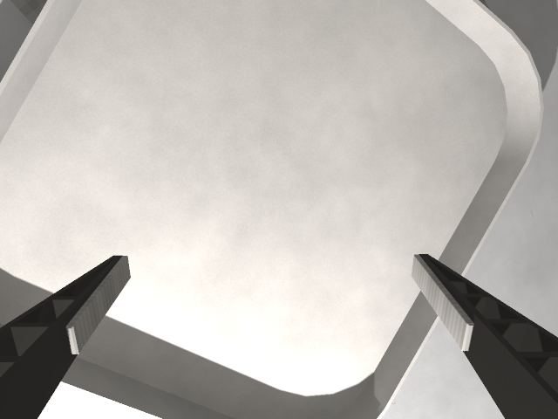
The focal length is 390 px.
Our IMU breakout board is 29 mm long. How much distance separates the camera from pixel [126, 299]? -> 225 mm.
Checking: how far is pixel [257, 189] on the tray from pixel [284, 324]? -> 89 mm.
